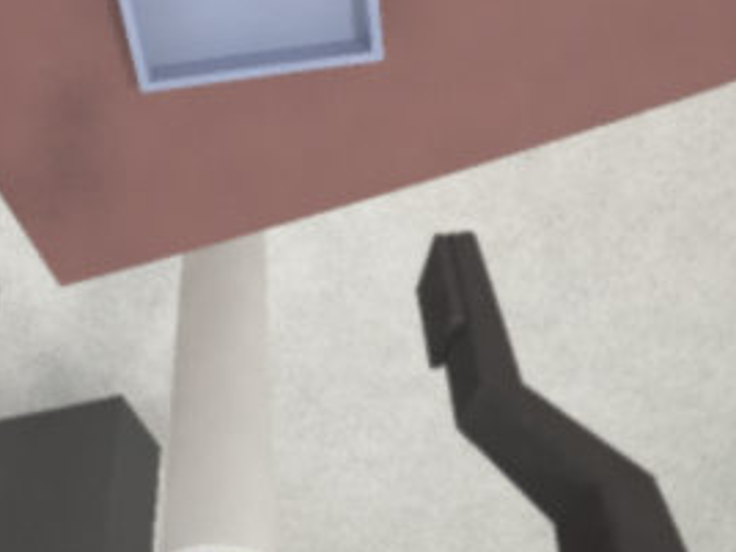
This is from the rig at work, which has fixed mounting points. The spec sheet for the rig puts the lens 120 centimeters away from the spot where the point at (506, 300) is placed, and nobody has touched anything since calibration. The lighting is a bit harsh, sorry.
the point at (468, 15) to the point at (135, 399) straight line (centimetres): 107.7
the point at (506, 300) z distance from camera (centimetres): 120
